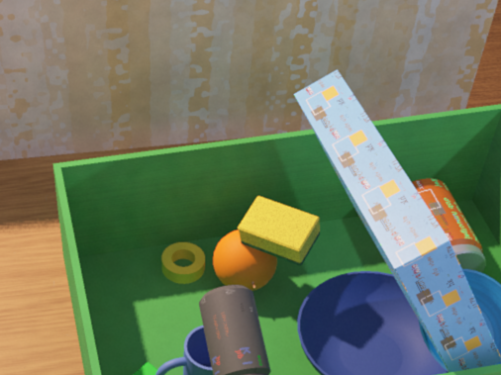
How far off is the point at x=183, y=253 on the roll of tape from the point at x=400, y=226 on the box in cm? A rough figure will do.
43
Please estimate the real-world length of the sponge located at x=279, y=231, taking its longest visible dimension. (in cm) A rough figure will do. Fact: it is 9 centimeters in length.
9
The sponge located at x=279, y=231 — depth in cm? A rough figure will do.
117
